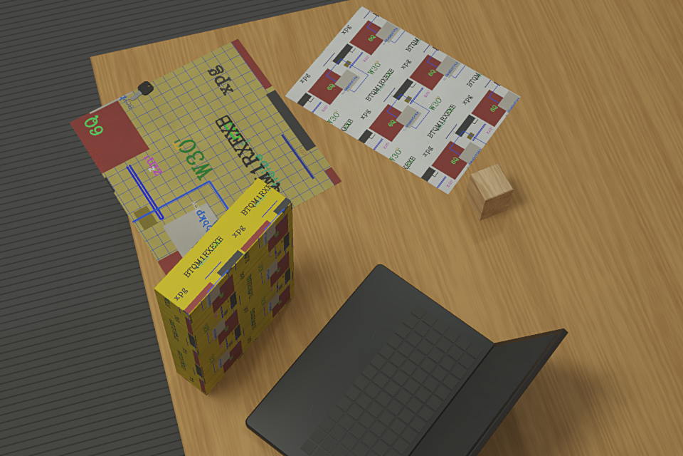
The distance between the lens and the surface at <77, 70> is 2.62 m.
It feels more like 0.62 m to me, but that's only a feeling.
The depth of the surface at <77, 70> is 2.62 m.
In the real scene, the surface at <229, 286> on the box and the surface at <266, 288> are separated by 0.13 m, point to point.
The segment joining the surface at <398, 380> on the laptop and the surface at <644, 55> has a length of 0.68 m.
